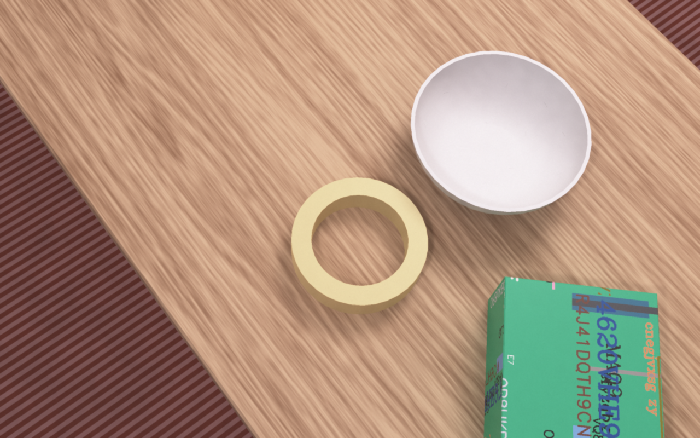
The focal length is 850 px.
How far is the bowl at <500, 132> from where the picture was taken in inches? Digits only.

28.8

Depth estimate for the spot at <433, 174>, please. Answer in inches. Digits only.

26.1

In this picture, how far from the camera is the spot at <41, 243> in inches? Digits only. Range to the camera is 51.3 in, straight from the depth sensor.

51.3

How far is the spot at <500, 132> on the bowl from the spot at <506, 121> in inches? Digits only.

0.5

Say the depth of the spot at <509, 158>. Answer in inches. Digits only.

28.5

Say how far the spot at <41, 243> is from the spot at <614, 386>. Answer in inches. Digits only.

38.1

